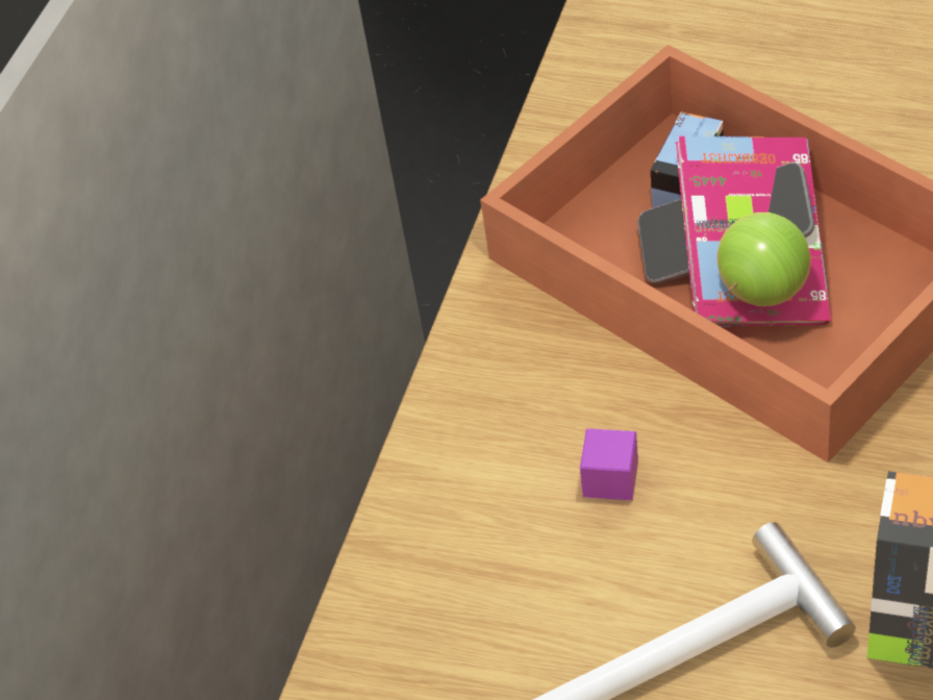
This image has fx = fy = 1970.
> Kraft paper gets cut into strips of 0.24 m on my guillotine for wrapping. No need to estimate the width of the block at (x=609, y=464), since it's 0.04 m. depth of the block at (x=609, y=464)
1.42 m
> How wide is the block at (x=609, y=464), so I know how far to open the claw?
0.04 m
